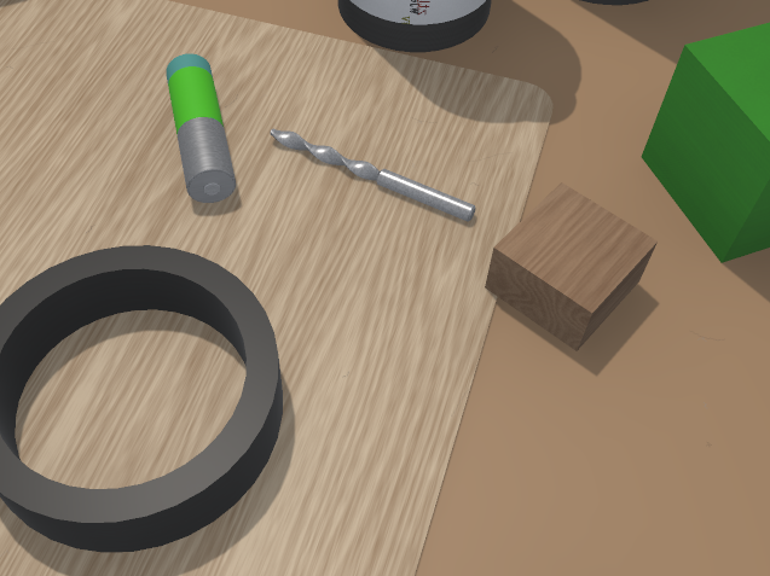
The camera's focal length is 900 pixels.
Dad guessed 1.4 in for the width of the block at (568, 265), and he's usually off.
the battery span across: 0.7 in.
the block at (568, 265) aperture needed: 1.7 in.
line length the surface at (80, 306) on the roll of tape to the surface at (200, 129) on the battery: 3.3 in.
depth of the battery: 13.3 in.
